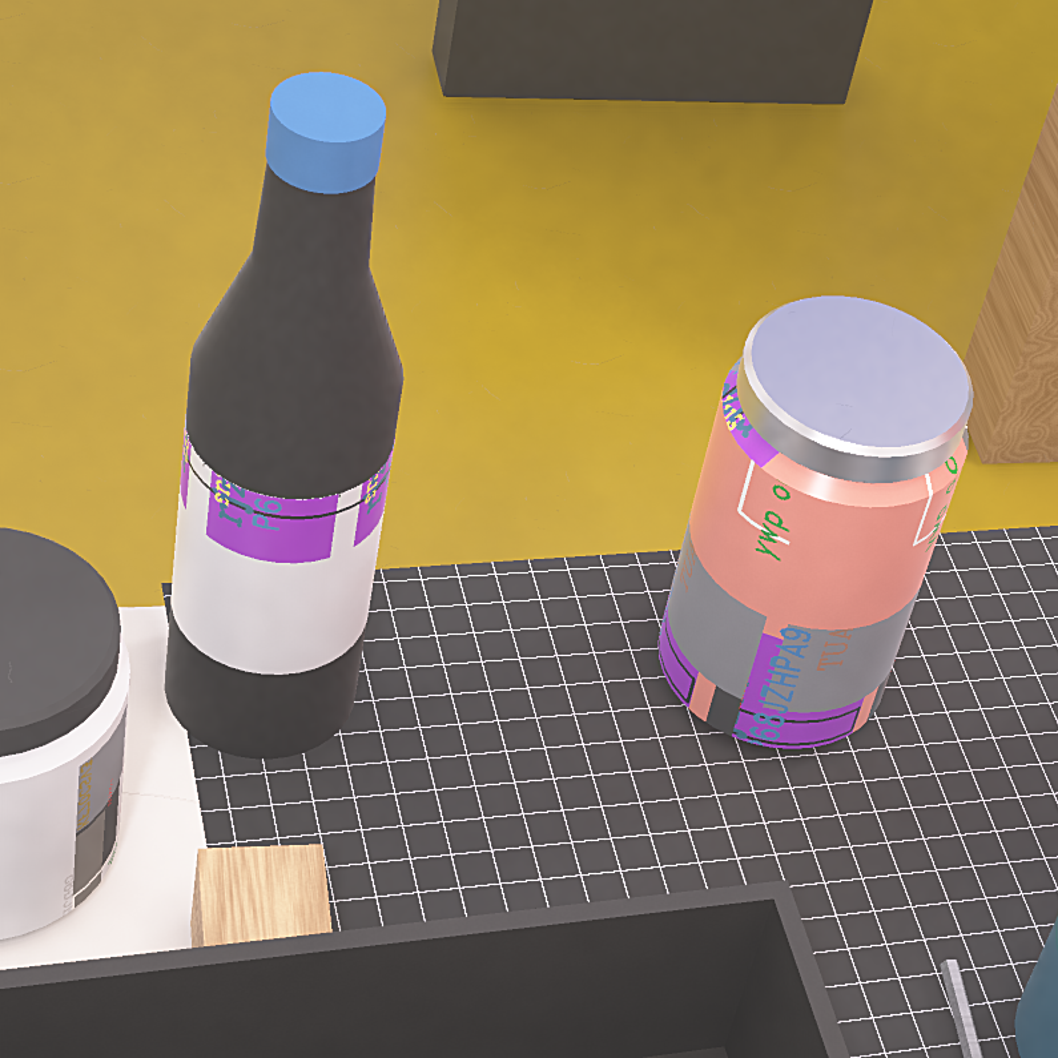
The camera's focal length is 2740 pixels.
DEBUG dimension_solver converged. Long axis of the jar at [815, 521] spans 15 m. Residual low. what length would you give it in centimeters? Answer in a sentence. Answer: I think there's been a mix-up: it looks like 15 centimetres, not 15 m.
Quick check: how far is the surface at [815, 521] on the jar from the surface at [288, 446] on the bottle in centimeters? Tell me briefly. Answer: roughly 16.1 centimetres
